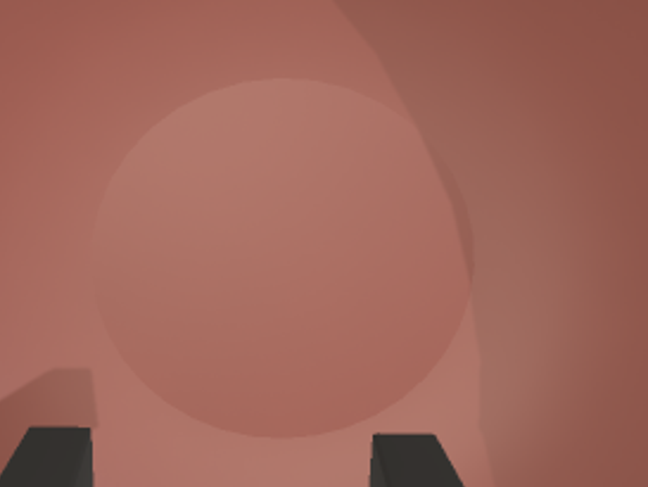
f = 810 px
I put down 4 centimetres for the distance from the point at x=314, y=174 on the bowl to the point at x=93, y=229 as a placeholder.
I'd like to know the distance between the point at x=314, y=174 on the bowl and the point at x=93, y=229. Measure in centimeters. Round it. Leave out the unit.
5
